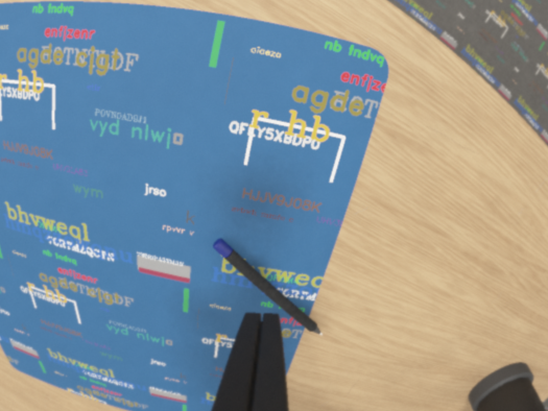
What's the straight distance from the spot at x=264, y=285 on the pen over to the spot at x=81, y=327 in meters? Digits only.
0.198
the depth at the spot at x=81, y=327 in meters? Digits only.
0.289
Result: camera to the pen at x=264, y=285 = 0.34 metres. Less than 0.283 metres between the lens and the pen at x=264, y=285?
nope
